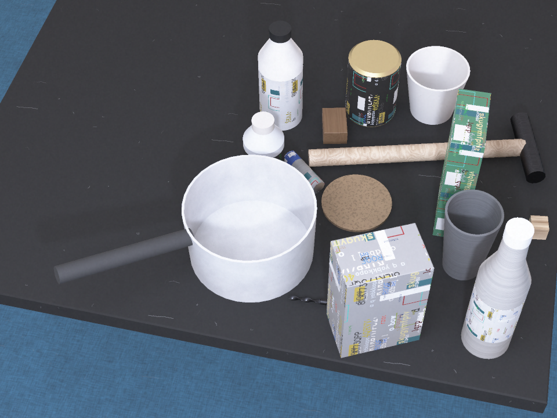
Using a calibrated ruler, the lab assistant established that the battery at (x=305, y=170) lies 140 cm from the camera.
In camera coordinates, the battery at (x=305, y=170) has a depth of 140 cm.
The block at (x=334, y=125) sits 144.5 cm from the camera.
